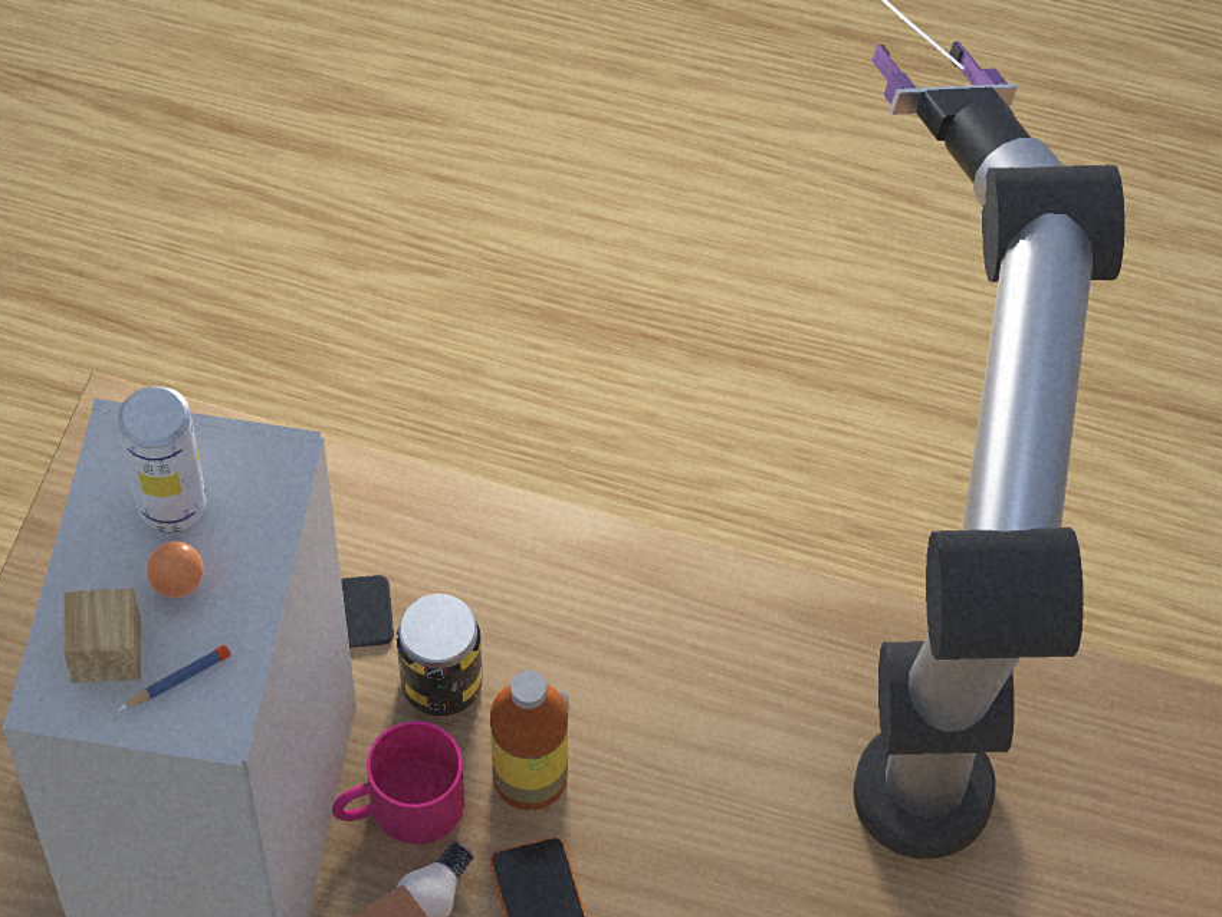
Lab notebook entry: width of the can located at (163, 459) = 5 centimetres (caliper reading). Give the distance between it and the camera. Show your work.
True span ≈ 5.0 cm (from the question)
Edges: (128, 466), (197, 452)
Span in pixels = √((197 − 128)² + (466 − 452)²) = 70 px
Focal length ≈ 3320 px
Depth = focal length × true span ÷ span in pixels = 3320 × 5.0 ÷ 70 = 237.1 cm
